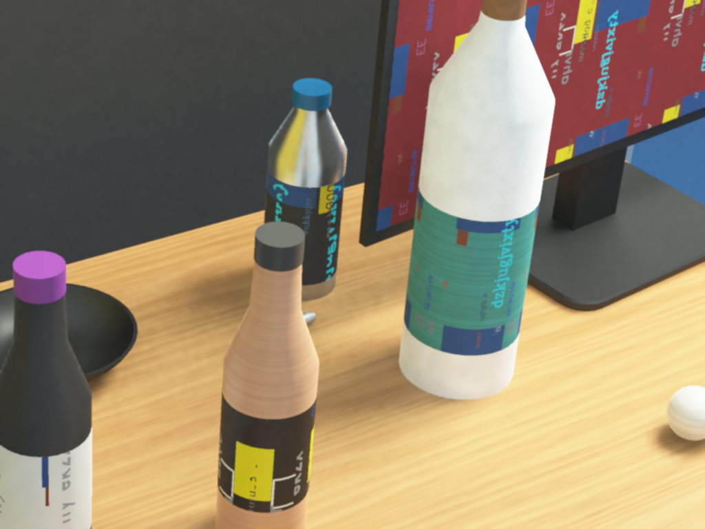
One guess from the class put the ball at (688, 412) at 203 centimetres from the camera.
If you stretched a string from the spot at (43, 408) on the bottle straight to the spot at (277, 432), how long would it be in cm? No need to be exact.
Approximately 15 centimetres
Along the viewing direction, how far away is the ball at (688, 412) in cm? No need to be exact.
Approximately 131 centimetres
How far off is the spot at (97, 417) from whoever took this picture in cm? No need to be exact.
Approximately 130 centimetres
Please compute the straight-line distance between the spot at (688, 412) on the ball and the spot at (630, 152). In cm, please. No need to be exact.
Approximately 170 centimetres
